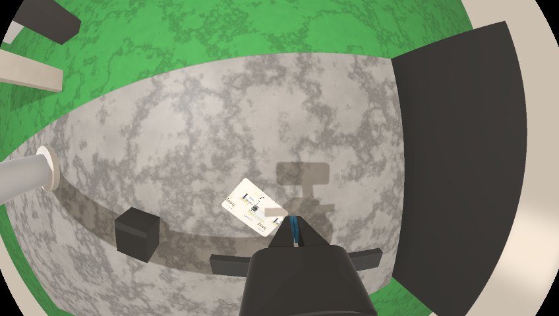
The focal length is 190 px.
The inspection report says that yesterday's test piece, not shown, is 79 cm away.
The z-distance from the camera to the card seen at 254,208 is 26 cm.
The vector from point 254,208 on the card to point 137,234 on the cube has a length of 17 cm.
